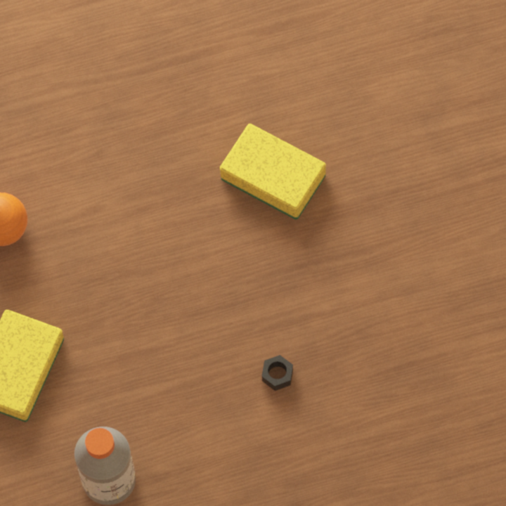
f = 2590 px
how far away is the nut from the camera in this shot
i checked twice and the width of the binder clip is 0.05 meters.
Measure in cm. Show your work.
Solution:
True size ≈ 3.2 cm
Opposite edges: (263, 370), (291, 375)
Apparent size = √((291 - 263)² + (375 - 370)²) = 28 px
Depth = focal length × true size / apparent size = 2590 × 3.2 / 28 = 296.0 cm
